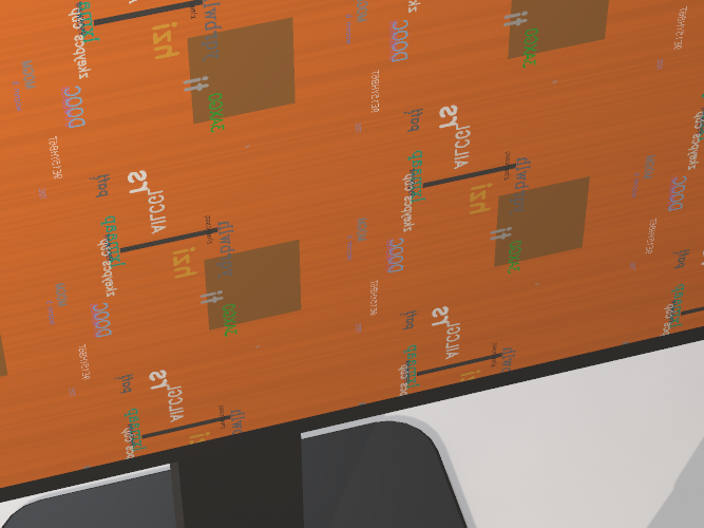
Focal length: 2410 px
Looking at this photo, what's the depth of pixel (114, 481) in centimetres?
Approx. 118.8 cm
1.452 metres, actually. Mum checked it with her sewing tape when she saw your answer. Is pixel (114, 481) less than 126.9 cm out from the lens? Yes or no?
No
